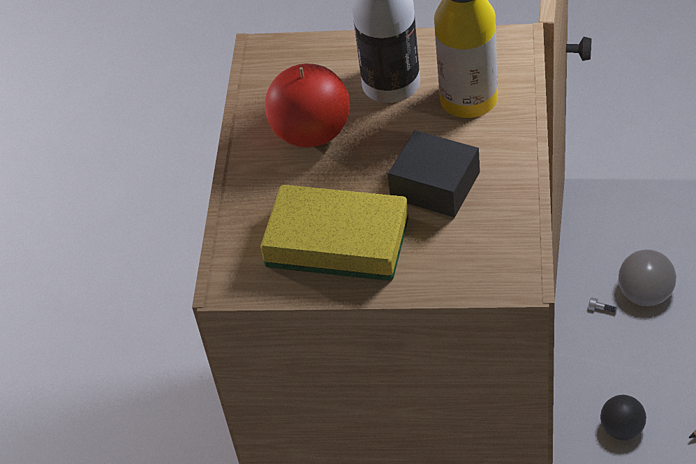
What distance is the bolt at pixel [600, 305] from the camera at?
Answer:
Approx. 67.2 inches
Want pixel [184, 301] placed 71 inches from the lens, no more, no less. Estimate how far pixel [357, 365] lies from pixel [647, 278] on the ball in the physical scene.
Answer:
Approx. 23.7 inches
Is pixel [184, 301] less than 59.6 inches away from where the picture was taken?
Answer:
Nope
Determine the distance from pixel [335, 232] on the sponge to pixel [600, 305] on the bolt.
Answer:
Approx. 25.9 inches
